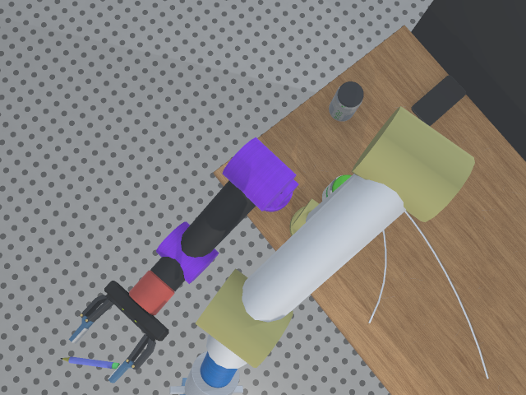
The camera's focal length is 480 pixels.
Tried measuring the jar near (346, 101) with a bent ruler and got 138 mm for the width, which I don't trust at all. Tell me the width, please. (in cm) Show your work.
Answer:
Depth ≈ 114.7 cm
Edges: (335, 94), (357, 108)
Span in the image = √((357 − 335)² + (108 − 94)²) = 26 px
Real span = depth × span in the image ÷ focal length = 114.7 × 26 ÷ 480 = 6.2 cm
